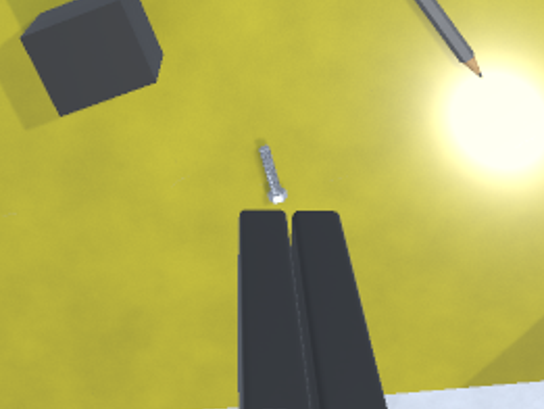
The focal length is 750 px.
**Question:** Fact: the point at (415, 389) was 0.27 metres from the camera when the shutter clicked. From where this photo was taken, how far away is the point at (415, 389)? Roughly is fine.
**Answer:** 0.27 metres from the camera.

